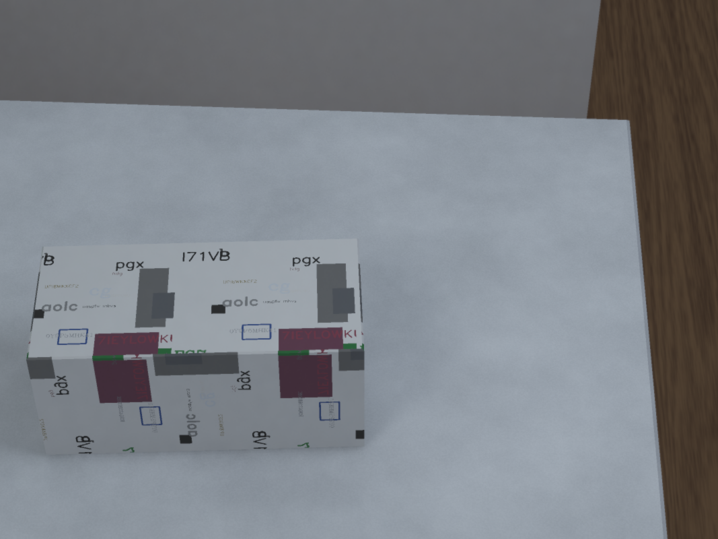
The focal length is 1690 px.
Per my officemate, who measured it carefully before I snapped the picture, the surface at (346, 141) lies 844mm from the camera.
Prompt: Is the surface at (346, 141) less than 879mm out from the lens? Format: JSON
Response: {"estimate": true}

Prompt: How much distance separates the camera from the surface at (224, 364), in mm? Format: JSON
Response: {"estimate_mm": 667}

